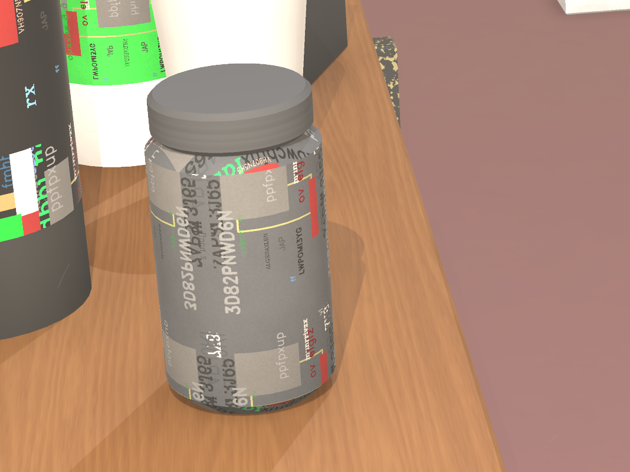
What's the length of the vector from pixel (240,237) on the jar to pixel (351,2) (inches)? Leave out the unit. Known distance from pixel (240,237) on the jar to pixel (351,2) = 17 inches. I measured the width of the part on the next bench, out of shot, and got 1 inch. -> 17
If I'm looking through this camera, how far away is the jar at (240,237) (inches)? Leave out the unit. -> 22.9
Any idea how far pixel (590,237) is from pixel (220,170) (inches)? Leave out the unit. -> 75
